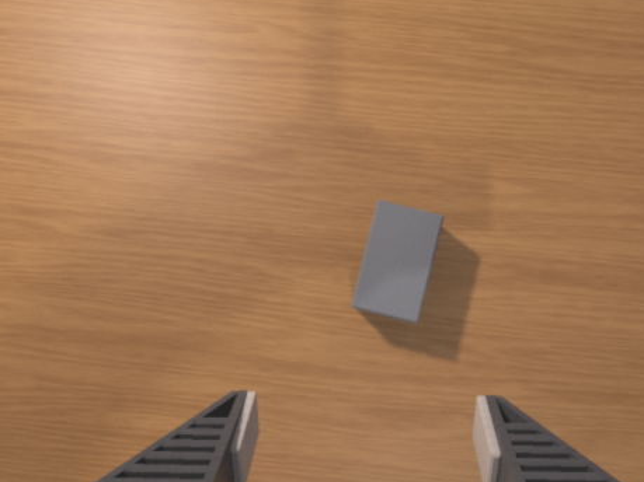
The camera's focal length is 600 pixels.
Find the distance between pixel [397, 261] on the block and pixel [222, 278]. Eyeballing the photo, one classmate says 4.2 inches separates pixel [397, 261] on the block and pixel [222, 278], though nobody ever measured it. 3.6 inches
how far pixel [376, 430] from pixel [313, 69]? 7.3 inches
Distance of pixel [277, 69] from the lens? 12.2 inches
